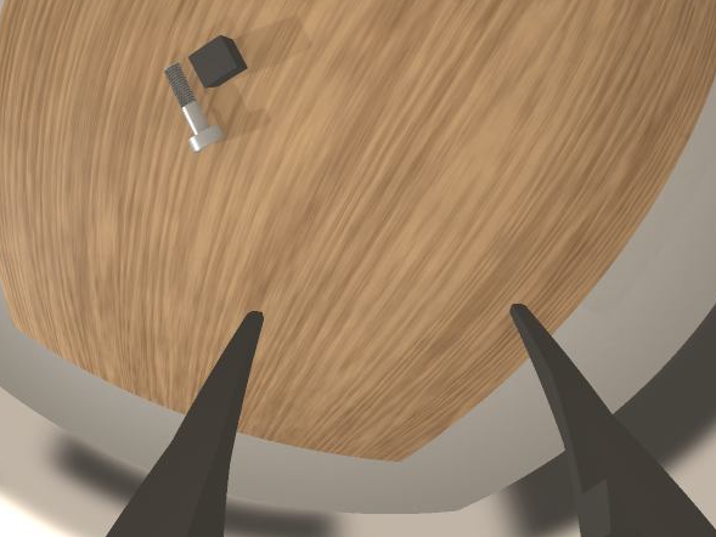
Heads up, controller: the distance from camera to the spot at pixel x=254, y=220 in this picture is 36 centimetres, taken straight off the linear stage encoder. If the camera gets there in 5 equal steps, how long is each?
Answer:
7.2 centimetres
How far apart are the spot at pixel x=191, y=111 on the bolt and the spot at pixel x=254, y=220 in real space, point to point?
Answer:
14.8 centimetres
